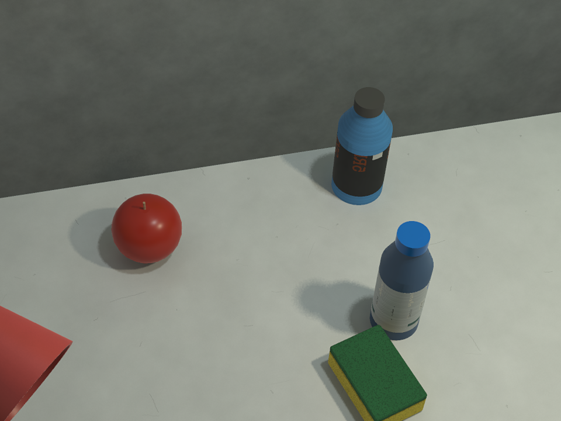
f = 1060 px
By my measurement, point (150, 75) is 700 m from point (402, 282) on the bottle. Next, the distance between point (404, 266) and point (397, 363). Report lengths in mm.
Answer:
100 mm
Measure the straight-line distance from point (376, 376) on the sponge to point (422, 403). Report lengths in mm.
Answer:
49 mm
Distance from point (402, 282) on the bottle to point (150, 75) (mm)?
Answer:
Roughly 698 mm. The 700 m figure must have the wrong number or unit.
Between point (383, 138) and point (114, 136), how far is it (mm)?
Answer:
660 mm
